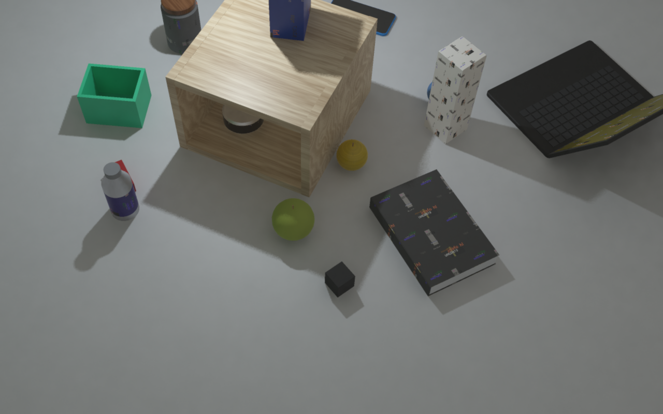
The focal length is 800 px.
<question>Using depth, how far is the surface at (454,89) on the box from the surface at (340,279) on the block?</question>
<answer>Approx. 43cm</answer>
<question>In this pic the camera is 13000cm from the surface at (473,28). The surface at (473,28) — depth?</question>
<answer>About 188cm, going by the photo. Is 13000cm a typo?</answer>
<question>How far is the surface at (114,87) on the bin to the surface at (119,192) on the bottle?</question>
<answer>Approx. 33cm</answer>
